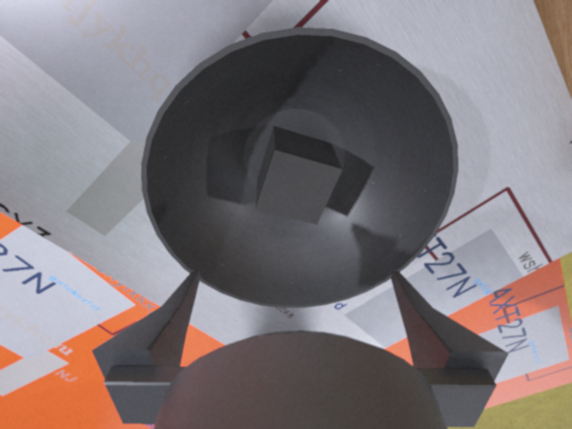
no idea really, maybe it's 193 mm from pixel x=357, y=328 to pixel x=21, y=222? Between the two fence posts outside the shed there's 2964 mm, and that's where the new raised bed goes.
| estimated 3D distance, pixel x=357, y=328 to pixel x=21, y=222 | 344 mm |
